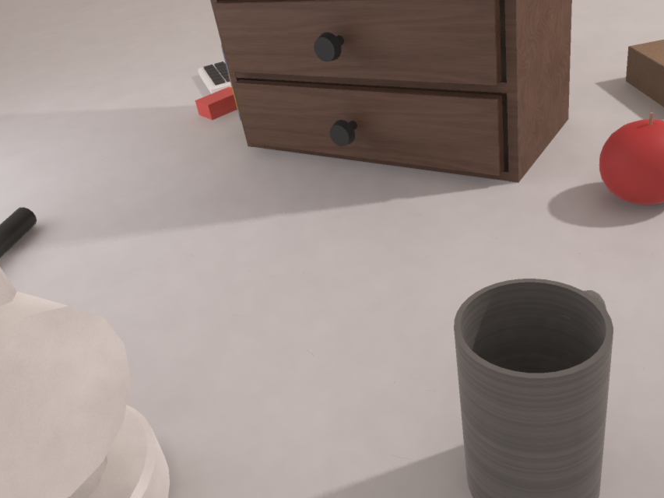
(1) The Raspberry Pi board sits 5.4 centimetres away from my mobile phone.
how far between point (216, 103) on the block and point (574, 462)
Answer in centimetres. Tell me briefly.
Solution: Somewhere around 74.1 centimetres.
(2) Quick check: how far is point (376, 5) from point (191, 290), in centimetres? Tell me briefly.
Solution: roughly 31.1 centimetres
